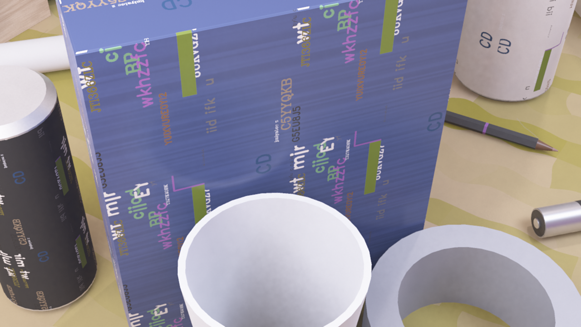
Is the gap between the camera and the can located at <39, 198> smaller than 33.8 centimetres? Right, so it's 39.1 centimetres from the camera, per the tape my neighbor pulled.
no
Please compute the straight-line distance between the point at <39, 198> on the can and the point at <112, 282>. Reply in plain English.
I get 9.2 centimetres.
